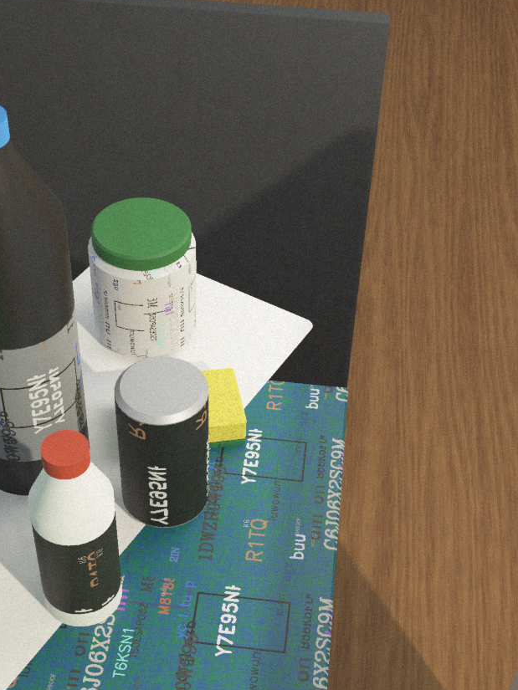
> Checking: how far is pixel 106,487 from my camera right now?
754 millimeters.
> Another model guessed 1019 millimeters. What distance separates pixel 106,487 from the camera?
754 millimeters.
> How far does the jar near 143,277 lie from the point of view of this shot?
942 millimeters.
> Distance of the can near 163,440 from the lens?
806 millimeters.
